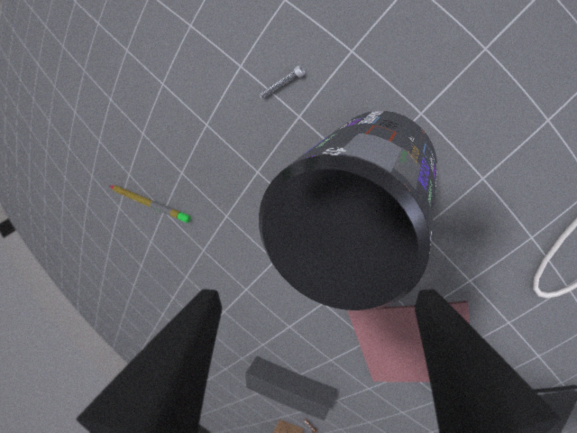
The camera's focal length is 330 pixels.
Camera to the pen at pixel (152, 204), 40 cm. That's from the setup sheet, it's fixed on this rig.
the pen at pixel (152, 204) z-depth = 40 cm
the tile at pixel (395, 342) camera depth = 34 cm
